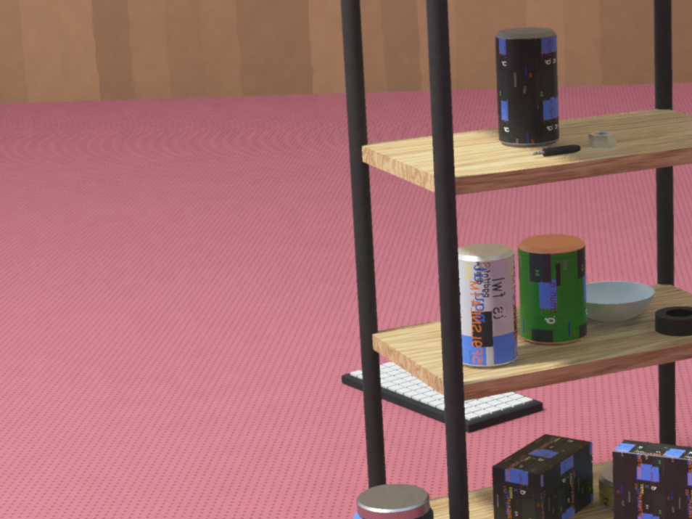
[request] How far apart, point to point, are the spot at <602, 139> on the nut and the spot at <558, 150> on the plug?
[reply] 0.06 metres
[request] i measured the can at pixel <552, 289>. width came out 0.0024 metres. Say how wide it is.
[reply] Roughly 0.07 metres. The 0.0024 metres figure must have the wrong number or unit.
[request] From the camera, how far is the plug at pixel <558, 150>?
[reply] 1.88 metres
